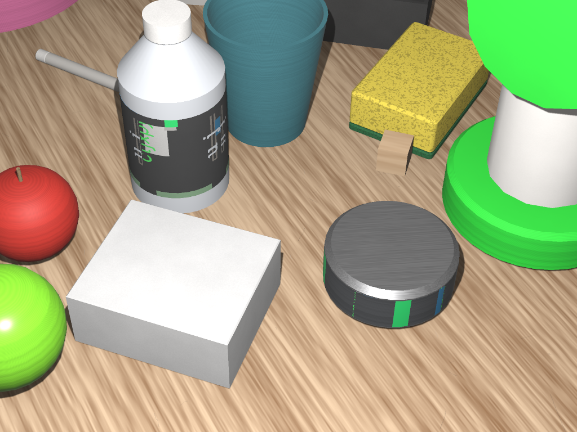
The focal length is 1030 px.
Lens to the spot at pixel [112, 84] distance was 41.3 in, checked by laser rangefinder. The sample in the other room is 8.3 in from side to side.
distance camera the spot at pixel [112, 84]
41.3 in
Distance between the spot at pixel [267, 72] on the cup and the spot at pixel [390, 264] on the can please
8.4 in
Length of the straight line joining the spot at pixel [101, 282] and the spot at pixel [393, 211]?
10 in
